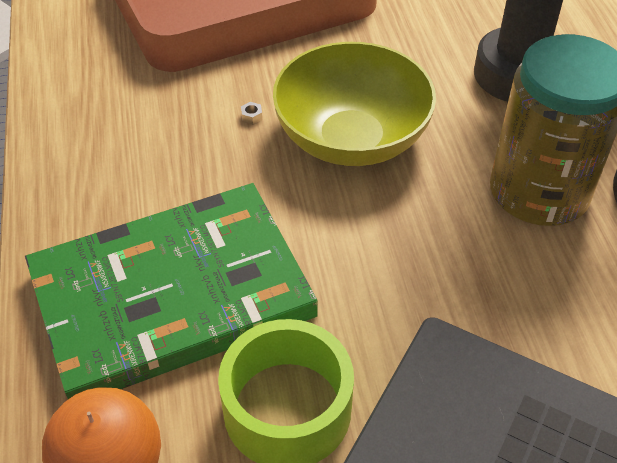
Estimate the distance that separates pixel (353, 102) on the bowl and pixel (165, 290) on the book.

28.3 cm

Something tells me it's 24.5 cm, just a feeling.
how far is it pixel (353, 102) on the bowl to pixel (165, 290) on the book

28.3 cm

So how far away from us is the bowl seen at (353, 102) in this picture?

83.6 cm

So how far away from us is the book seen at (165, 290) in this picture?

67.2 cm

